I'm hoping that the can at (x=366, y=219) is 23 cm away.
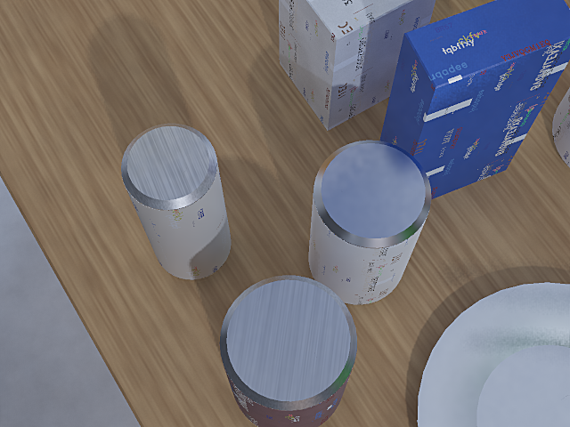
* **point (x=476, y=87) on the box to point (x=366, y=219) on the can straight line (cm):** 9
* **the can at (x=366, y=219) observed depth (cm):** 46
